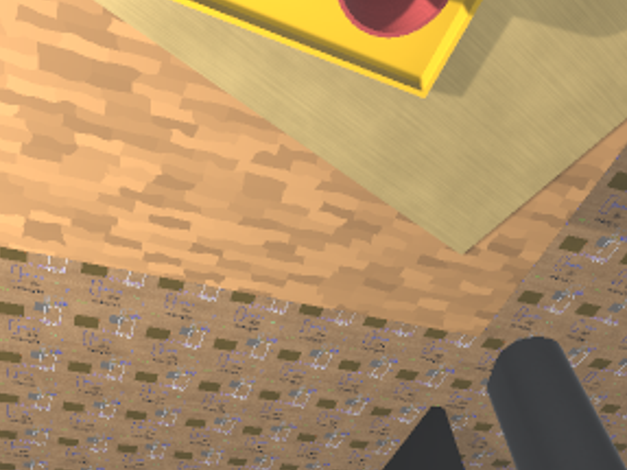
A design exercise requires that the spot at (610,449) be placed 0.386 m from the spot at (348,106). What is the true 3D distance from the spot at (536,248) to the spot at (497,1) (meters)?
Close to 0.257 m.
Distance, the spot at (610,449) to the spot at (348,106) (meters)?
Looks like 0.433 m.
